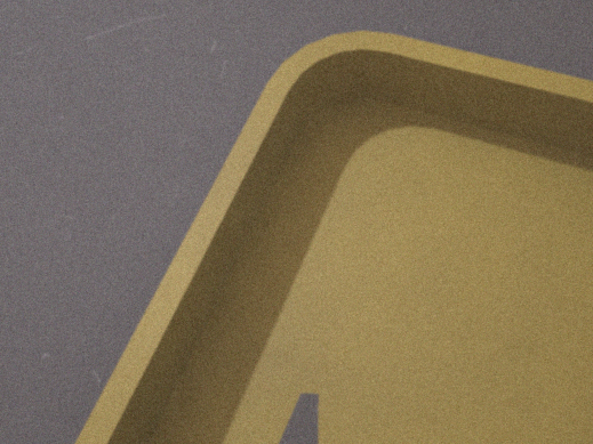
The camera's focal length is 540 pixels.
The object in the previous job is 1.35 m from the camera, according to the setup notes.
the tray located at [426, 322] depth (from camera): 0.16 m.
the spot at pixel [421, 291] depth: 0.16 m.
